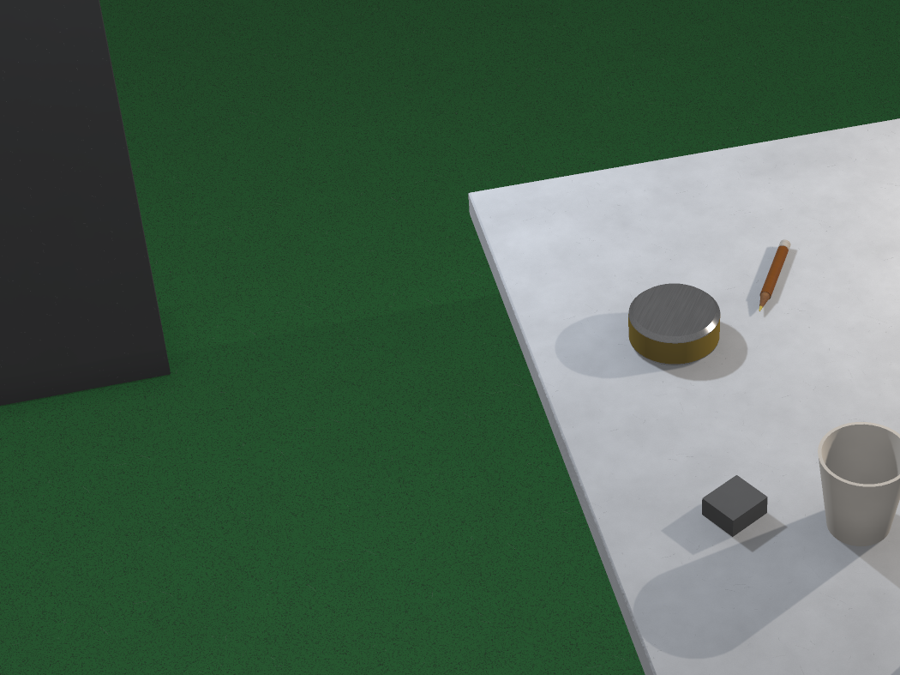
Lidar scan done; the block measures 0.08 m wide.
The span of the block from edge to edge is 0.08 m.
